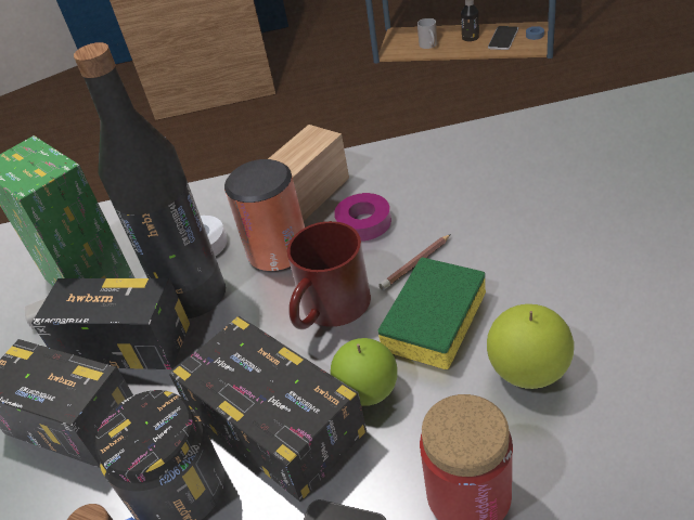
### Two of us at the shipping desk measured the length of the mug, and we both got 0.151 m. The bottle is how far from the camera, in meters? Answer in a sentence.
In camera coordinates, the bottle has a depth of 0.941 m.

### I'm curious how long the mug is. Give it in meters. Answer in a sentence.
The overall length of the mug works out to 0.151 m.

